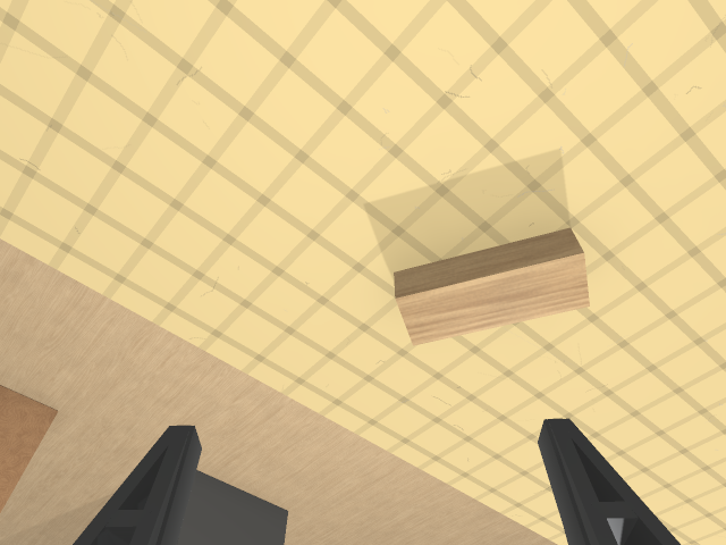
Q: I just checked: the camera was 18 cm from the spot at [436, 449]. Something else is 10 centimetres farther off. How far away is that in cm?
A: 28
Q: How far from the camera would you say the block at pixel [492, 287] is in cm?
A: 12.6
